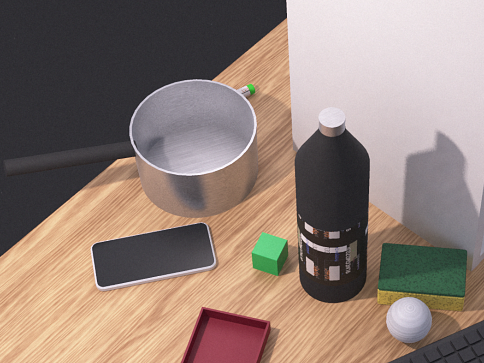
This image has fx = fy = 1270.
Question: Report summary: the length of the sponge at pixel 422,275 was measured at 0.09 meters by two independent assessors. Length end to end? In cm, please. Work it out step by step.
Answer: Actual span = 9.0 cm (from the question)
So the length is 9.0 cm.
